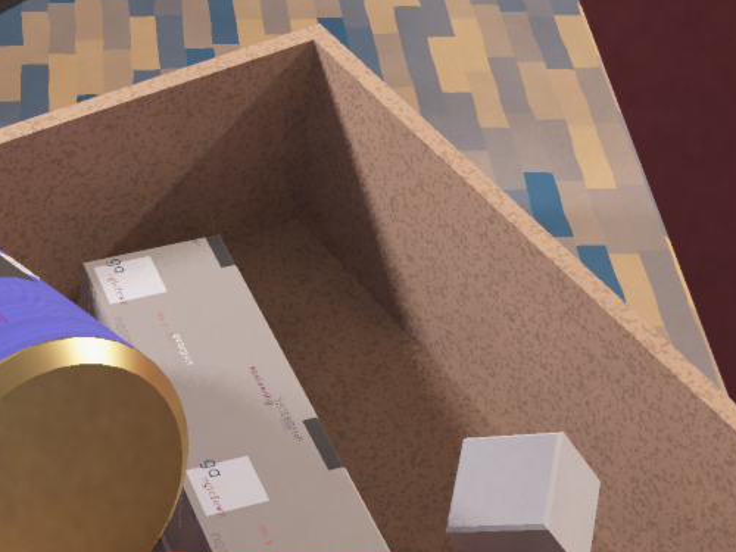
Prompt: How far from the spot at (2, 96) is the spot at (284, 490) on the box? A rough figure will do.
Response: 0.24 m.

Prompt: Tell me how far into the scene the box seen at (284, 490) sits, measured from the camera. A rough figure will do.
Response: 0.46 m.

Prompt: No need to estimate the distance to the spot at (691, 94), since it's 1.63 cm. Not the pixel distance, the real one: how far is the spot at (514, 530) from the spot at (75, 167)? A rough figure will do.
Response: 0.18 m.

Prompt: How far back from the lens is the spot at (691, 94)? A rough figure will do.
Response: I think there's been a mix-up: it looks like 1.63 m, not 1.63 cm.

